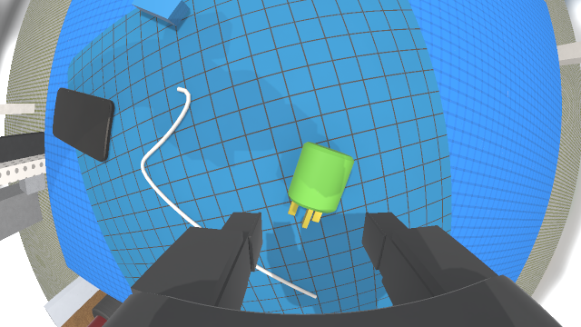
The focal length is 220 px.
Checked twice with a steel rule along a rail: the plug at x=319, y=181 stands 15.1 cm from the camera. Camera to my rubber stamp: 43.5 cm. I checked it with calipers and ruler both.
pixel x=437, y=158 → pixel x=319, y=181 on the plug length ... 13.6 cm.
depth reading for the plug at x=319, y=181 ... 15.1 cm.
